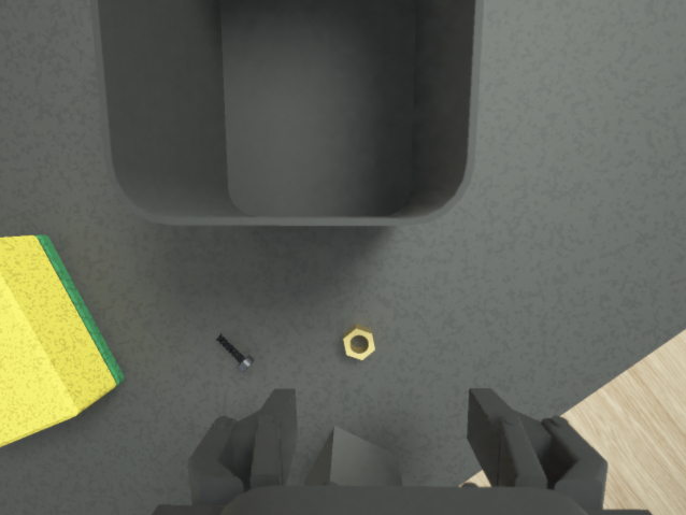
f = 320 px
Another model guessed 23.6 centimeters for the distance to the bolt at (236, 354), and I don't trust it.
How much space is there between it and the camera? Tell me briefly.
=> I'd say 18.4 centimeters.
